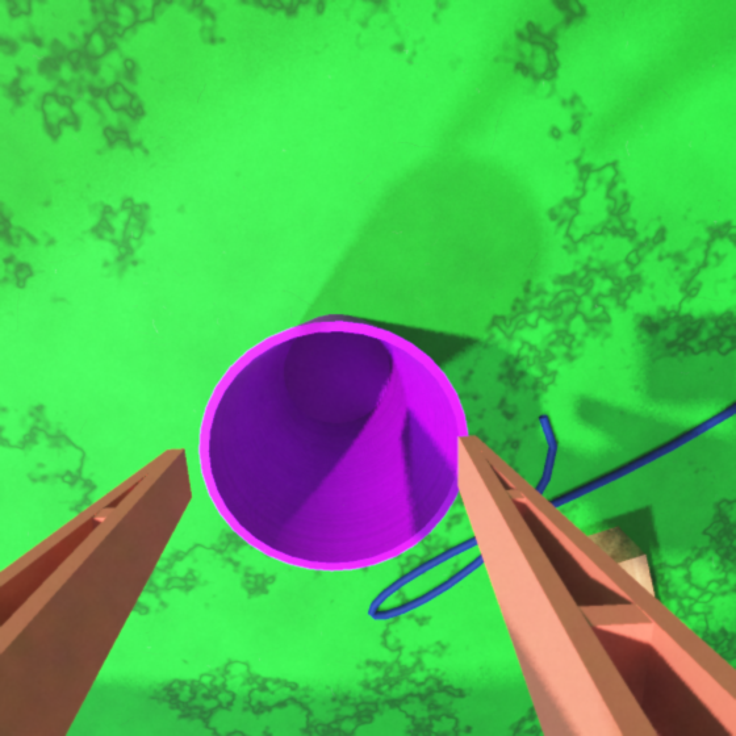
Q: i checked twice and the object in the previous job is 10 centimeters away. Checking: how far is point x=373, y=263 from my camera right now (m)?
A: 0.254 m.
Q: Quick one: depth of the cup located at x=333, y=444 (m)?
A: 0.248 m.
